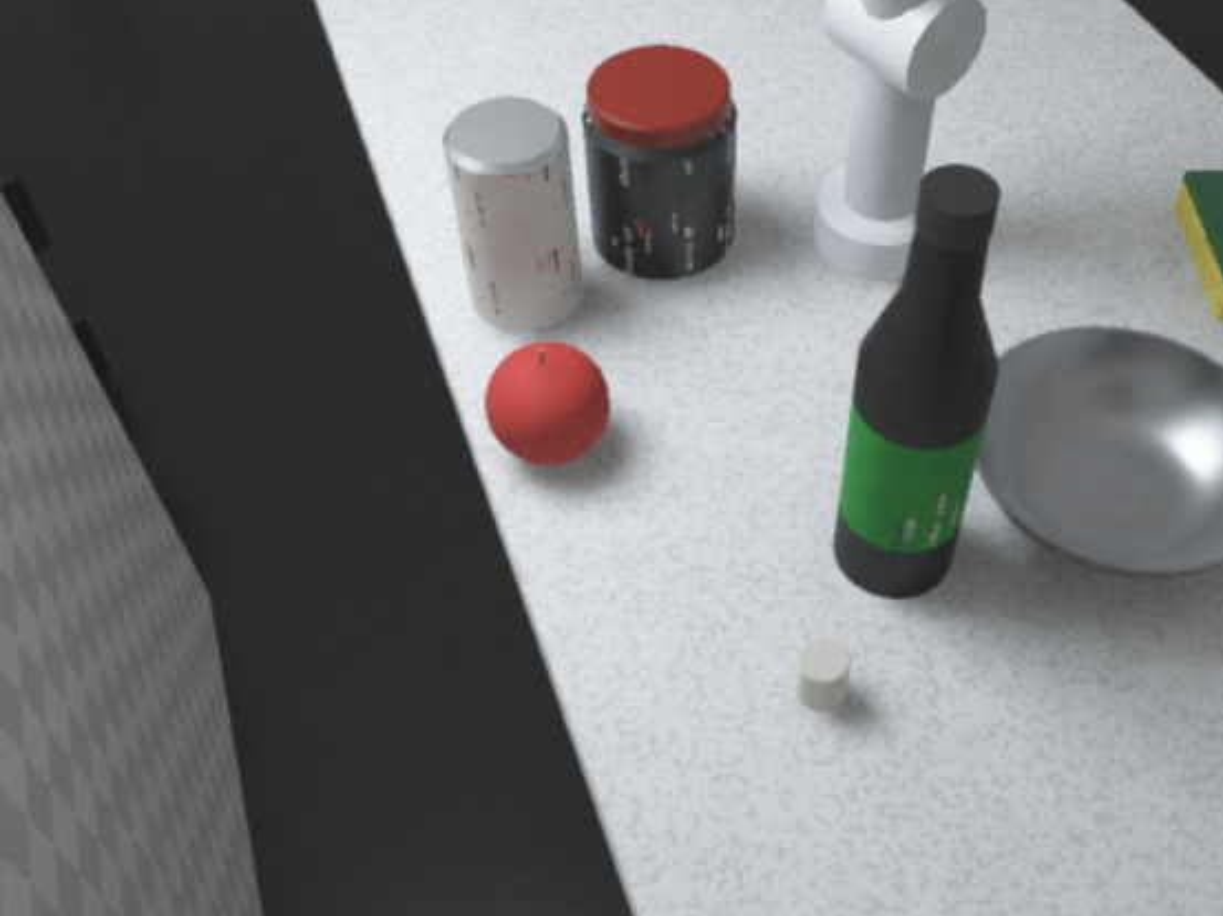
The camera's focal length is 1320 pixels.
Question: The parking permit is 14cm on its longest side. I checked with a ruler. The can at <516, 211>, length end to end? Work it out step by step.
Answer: Depth ≈ 72.6 cm
Edge pixels: (501, 97), (524, 331)
Size in pixels = √((524 - 501)² + (331 - 97)²) = 235 px
True size = depth × size in pixels / focal length = 72.6 × 235 / 1320 = 12.9 cm
